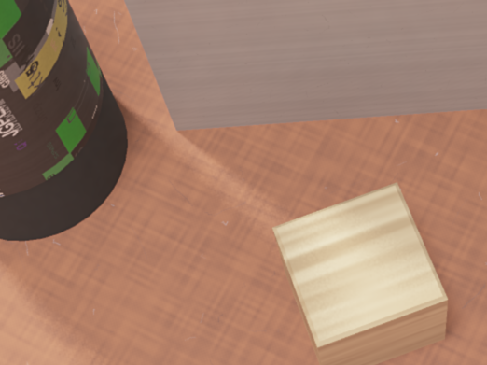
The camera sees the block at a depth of 15 inches.
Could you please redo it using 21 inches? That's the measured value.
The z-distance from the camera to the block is 21 inches.
